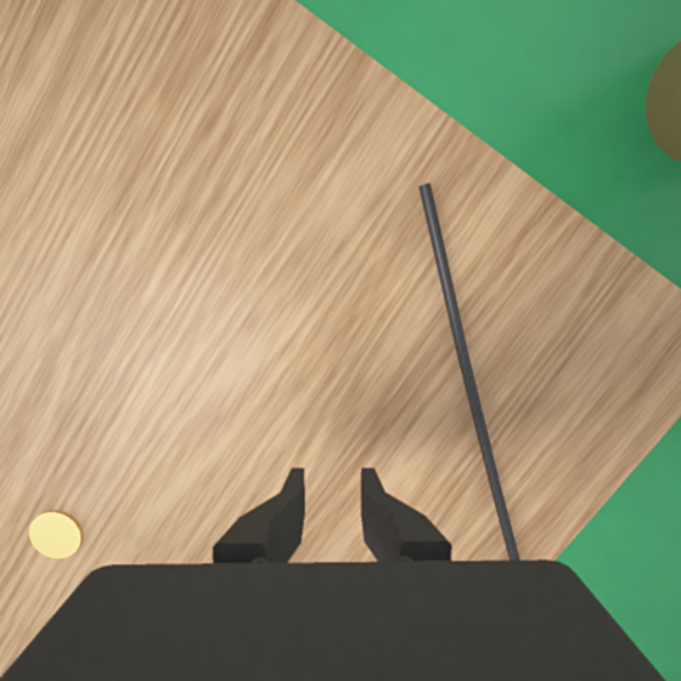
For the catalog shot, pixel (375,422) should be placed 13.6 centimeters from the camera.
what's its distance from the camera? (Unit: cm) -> I'd say 18 cm.
